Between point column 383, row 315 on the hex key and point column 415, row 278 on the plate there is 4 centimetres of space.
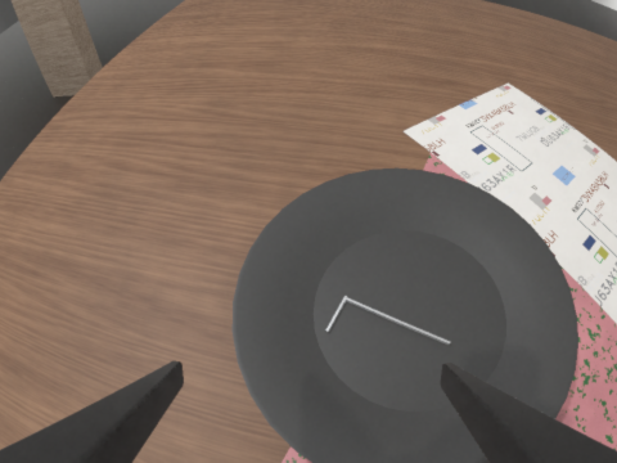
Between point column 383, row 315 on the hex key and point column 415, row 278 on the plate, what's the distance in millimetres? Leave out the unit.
40
